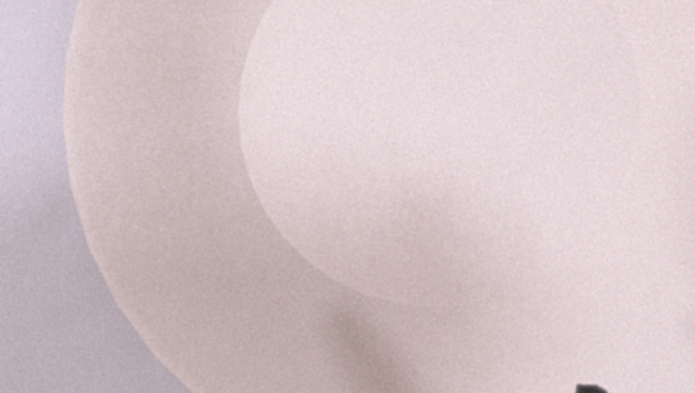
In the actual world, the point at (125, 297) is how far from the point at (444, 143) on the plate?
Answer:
About 3.1 inches
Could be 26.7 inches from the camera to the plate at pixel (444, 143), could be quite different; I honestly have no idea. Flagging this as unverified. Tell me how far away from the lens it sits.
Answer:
About 8.5 inches
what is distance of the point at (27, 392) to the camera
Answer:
About 9 inches
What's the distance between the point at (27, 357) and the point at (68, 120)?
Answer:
About 2.6 inches
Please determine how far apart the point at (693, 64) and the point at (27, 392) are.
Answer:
About 6.7 inches
